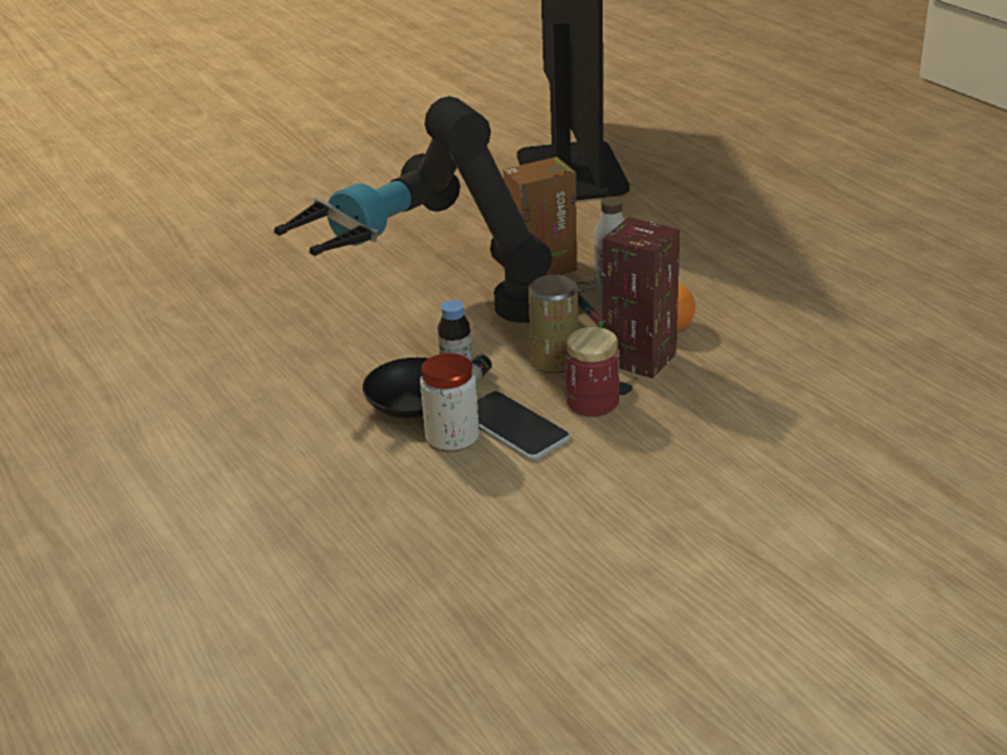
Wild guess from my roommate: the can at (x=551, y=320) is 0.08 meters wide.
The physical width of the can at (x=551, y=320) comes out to 0.06 meters.
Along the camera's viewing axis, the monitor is 2.24 meters out.
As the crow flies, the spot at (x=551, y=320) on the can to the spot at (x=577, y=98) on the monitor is 0.56 meters.
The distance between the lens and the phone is 1.77 meters.
